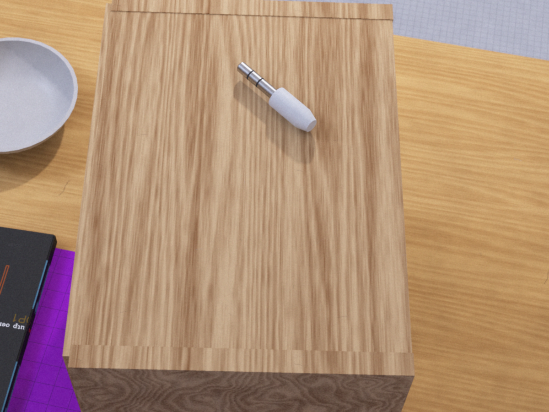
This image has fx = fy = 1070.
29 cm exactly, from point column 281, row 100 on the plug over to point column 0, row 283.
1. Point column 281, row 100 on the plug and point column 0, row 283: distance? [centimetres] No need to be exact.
29 cm.
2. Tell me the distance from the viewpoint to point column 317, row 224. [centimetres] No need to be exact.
55 cm.
